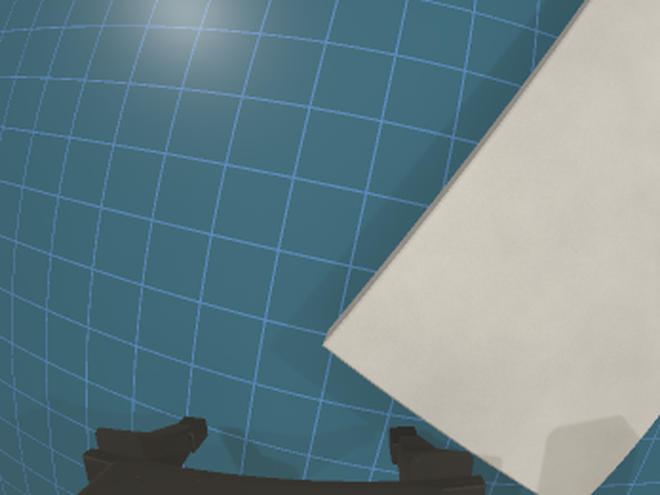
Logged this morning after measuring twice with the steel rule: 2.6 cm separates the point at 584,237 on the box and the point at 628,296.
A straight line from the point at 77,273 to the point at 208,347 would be 6.2 cm long.
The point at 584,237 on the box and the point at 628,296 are 2.6 cm apart.
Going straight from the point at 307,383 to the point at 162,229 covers 7.3 cm.
